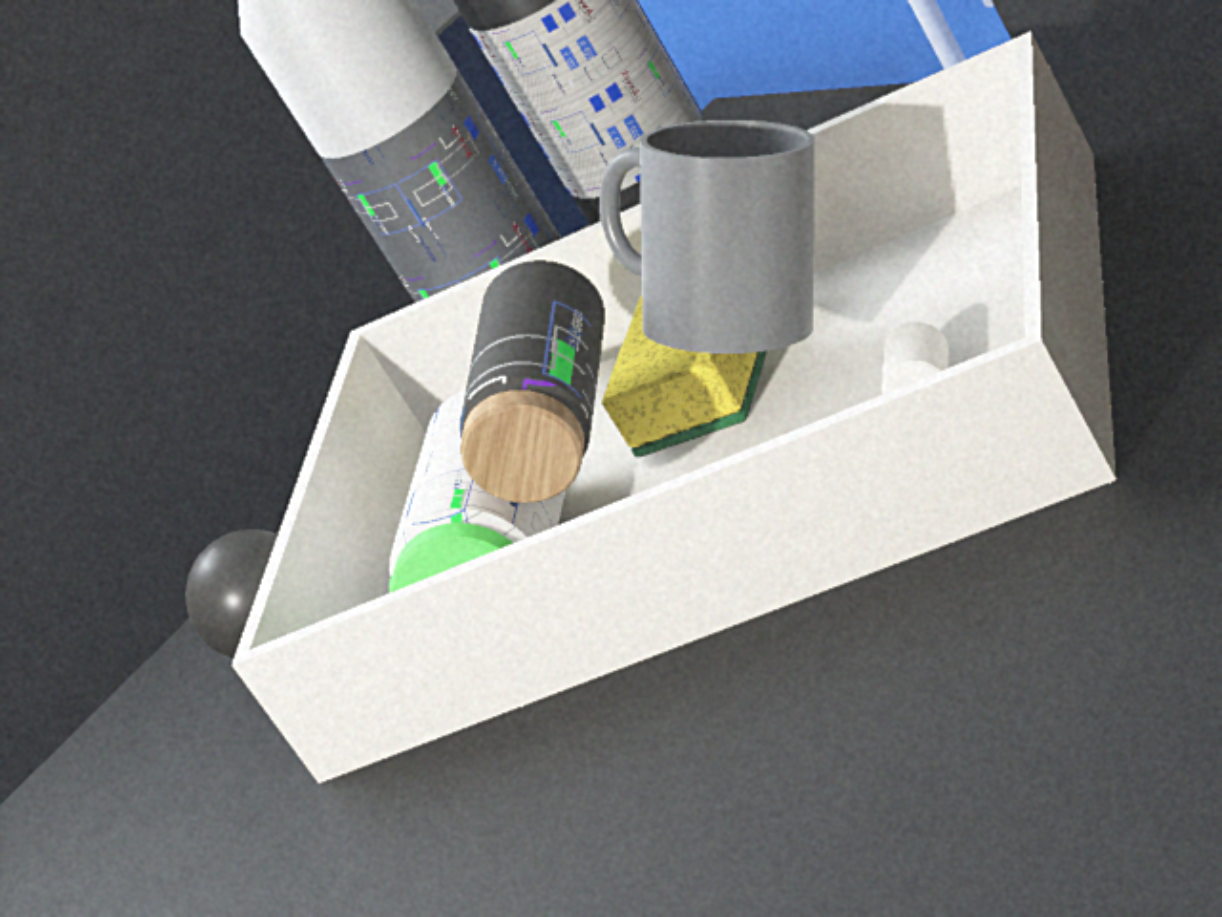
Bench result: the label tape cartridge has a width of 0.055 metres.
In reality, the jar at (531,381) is 0.06 metres wide.
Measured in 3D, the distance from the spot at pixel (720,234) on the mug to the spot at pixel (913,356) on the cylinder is 0.11 metres.
